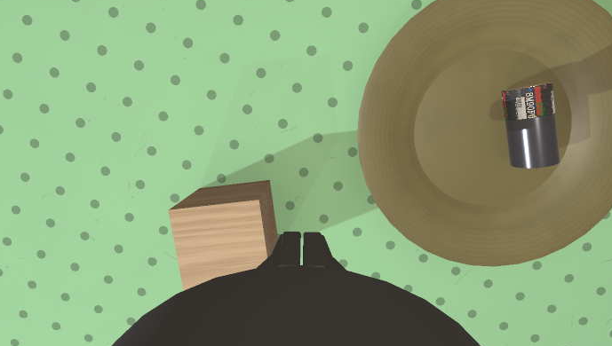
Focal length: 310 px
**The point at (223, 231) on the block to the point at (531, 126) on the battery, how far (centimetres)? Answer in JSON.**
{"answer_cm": 19.3}

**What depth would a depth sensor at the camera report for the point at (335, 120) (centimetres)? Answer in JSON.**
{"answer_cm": 21.5}

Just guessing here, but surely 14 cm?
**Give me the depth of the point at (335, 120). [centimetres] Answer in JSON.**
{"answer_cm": 21.5}

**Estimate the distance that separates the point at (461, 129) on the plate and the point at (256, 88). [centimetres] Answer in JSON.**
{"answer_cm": 14.3}

